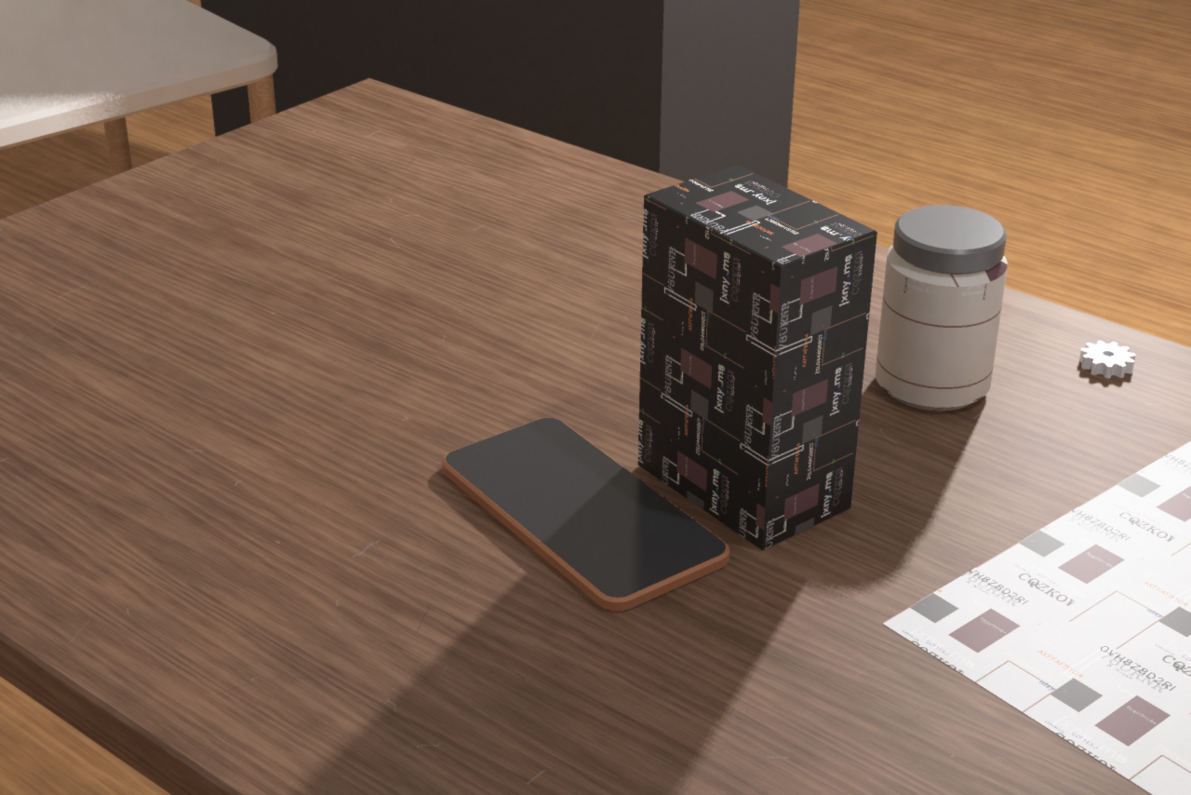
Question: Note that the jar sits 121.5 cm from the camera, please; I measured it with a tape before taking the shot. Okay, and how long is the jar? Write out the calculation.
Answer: Depth ≈ 121.5 cm (your figure)
Opposite edges: (932, 409), (952, 205)
Size in pixels = sqrt((952 - 932)^2 + (409 - 205)^2) = 205 px
Focal length ≈ 1790 px
True size = depth * size in pixels / focal length = 121.5 * 205 / 1790 = 13.9 cm
